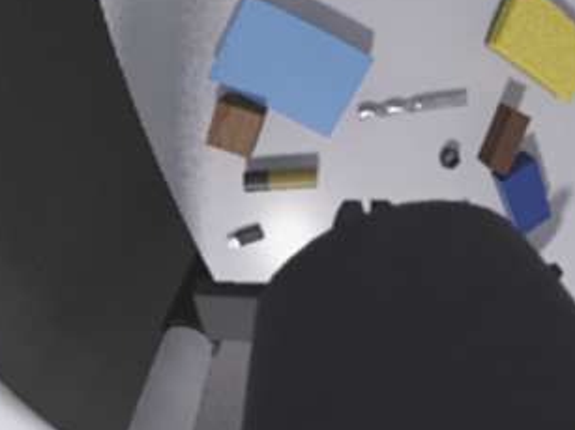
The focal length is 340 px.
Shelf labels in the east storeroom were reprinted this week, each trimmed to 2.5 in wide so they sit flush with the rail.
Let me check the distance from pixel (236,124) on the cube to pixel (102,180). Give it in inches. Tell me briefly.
approx 17 in

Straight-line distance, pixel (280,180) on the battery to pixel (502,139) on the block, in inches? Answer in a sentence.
The distance is about 8.4 in.

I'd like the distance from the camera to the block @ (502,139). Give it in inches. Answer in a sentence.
It's 10.3 in away.

